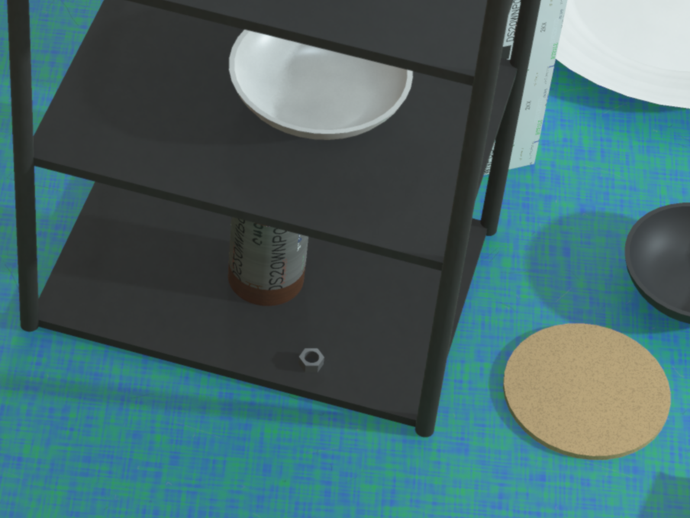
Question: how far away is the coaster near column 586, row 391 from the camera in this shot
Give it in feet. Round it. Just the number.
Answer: 4

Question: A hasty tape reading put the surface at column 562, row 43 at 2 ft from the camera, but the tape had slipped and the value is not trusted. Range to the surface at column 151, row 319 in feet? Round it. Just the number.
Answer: 5

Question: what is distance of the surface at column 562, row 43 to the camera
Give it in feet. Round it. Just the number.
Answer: 5

